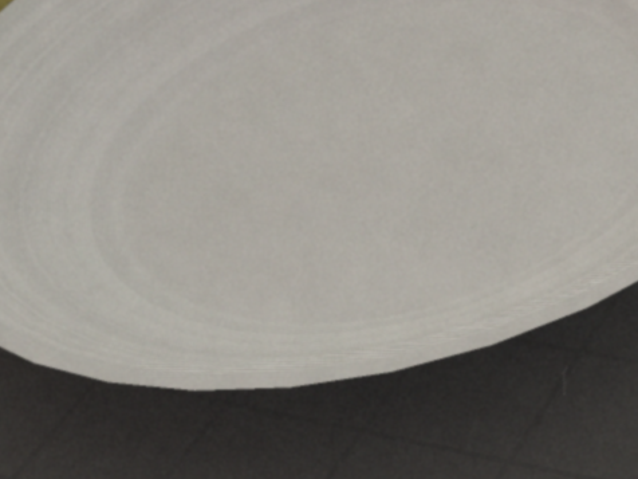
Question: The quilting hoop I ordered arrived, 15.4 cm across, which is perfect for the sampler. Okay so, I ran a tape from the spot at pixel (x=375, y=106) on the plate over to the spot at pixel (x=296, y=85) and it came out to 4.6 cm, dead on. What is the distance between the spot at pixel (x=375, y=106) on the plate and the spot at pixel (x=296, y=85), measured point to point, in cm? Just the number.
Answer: 4.6

